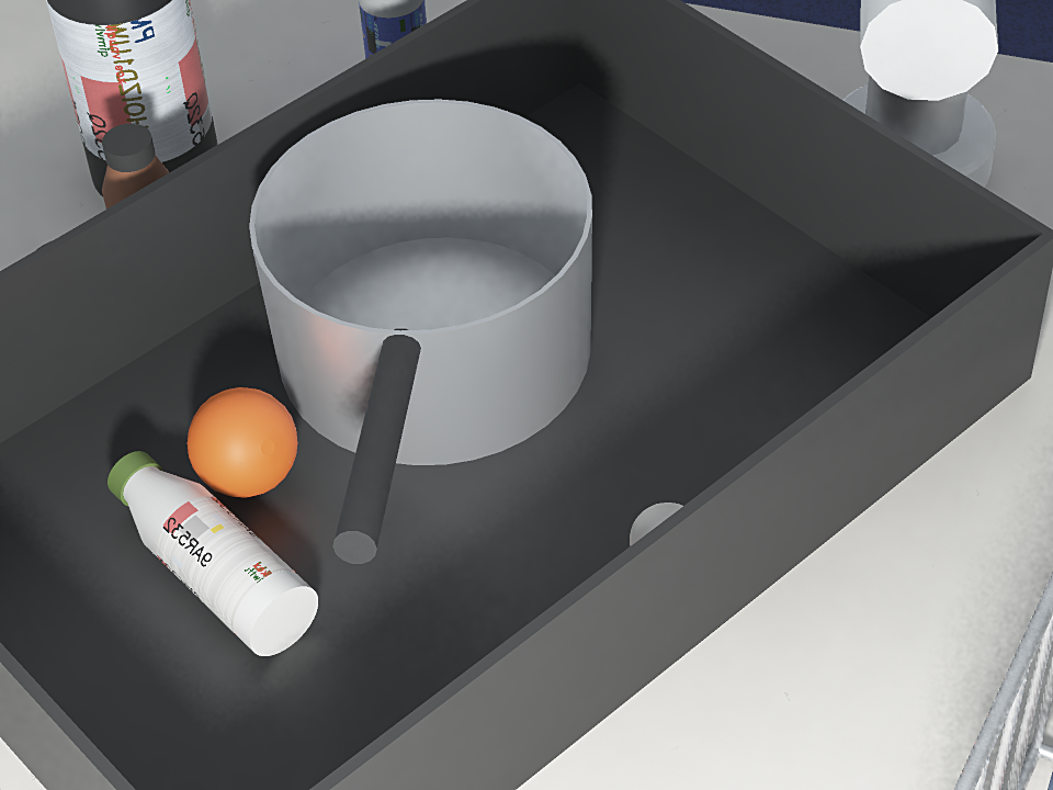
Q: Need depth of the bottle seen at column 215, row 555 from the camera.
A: 118 cm
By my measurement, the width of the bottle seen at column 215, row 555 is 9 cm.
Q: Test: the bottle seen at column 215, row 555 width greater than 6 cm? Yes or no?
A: yes
